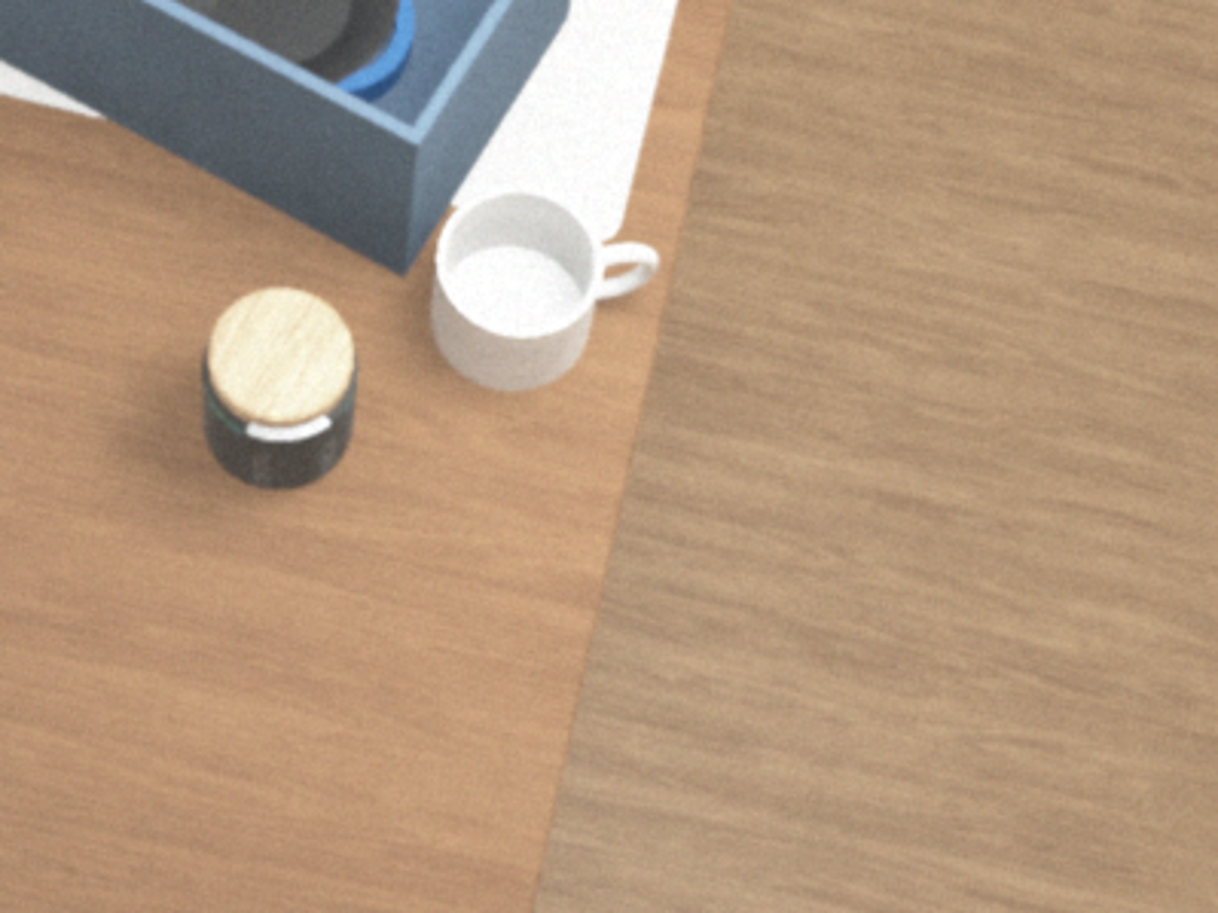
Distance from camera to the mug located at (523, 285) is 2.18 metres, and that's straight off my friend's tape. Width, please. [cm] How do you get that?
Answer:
Depth ≈ 218.0 cm, as given
Edge pixels: (452, 218), (584, 337)
Apparent size = √((584 - 452)² + (337 - 218)²) = 178 px
Focal length ≈ 3530 px
Actual size = depth · apparent size / focal length = 218.0 · 178 / 3530 = 11.0 cm
